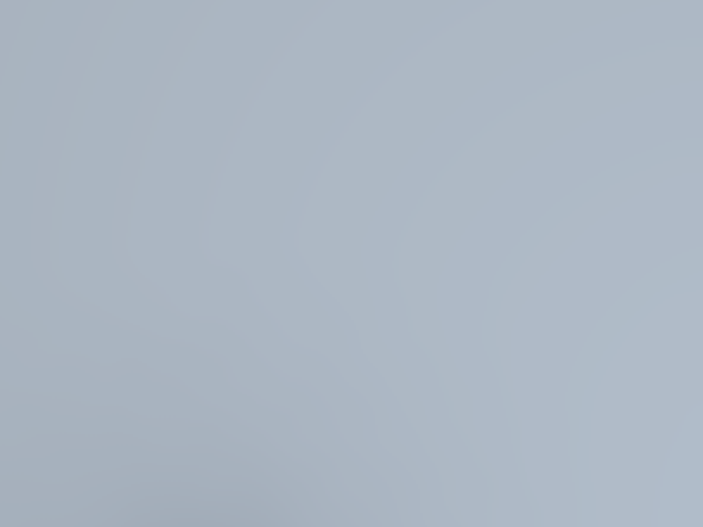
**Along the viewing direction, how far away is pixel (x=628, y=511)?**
Approx. 0.143 m

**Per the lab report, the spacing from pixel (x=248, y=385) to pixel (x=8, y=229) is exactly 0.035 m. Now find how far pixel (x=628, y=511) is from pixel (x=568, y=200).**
Approx. 0.043 m

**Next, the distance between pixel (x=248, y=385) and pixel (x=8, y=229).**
0.035 m

